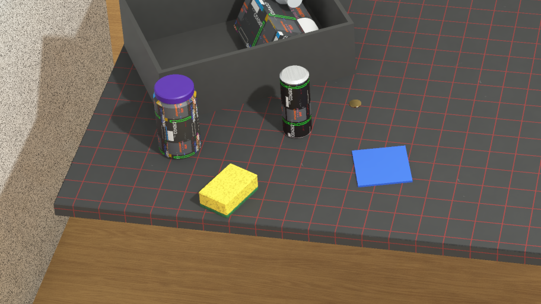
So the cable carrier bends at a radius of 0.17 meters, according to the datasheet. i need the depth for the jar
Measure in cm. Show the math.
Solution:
True span ≈ 7.5 cm
Endpoints: (155, 118), (197, 114)
Apparent span = √((197 − 155)² + (118 − 114)²) = 42 px
Focal length ≈ 2130 px
Depth = focal length × true span / apparent span = 2130 × 7.5 / 42 = 380.4 cm
